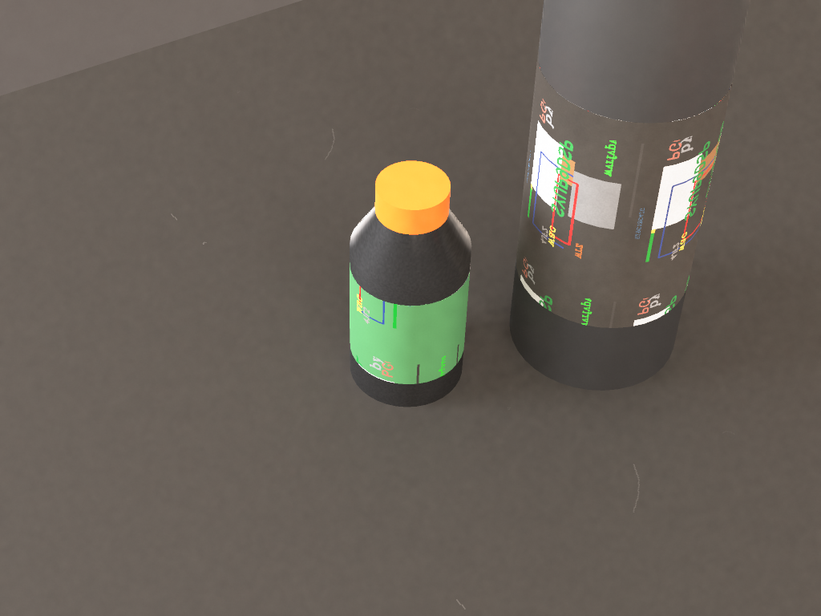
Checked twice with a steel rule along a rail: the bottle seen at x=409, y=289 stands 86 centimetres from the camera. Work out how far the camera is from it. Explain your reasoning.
Distance from the camera ≈ 86.0 cm (as stated)
There's nothing to calculate: the depth is 86.0 cm.
